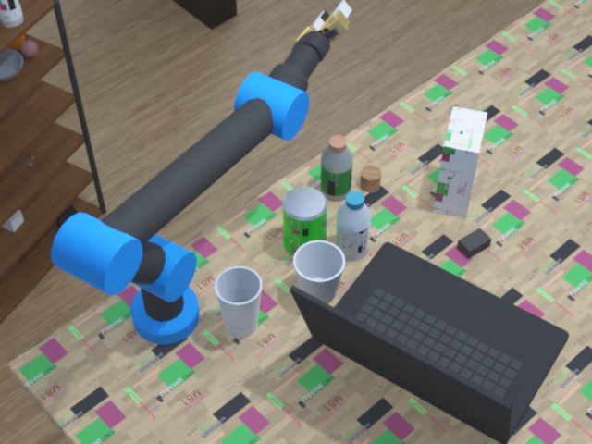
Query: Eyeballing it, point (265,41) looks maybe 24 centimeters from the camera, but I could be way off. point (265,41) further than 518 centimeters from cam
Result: no
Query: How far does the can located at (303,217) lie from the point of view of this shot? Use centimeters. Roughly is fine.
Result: Its depth is about 164 centimeters.
